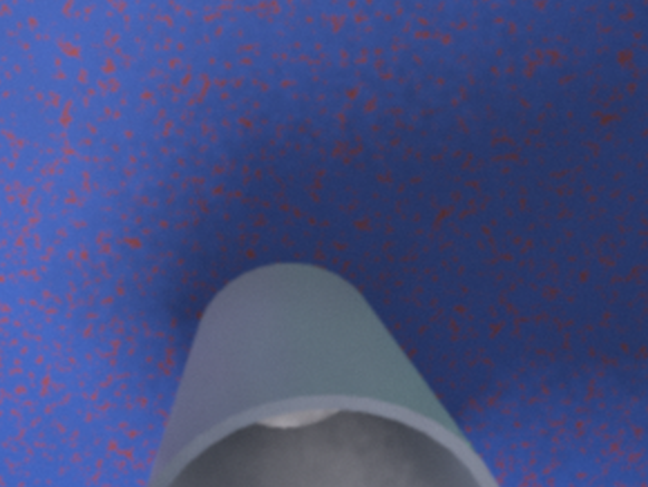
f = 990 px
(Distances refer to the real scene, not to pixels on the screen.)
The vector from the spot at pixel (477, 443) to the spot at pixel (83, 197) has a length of 14.2 centimeters.
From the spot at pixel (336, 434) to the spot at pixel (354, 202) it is 6.8 centimeters.
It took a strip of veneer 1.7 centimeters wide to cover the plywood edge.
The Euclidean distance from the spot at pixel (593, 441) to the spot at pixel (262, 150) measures 13.9 centimeters.
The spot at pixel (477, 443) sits 31.1 centimeters from the camera.
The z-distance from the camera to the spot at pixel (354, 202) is 28.1 centimeters.
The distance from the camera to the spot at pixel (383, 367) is 21 centimeters.
